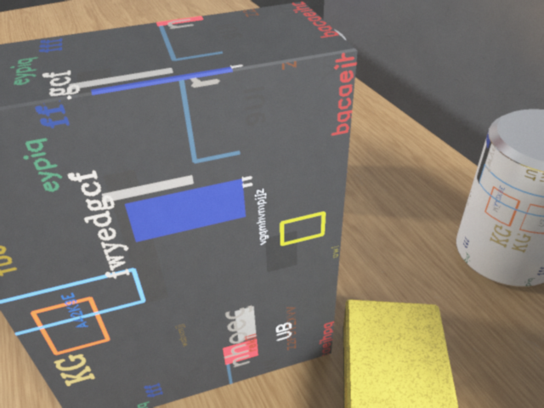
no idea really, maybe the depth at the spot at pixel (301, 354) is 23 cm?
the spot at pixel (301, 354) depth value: 31 cm
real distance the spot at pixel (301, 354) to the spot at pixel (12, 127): 22 cm
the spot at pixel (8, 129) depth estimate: 17 cm
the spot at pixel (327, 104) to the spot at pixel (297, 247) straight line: 8 cm
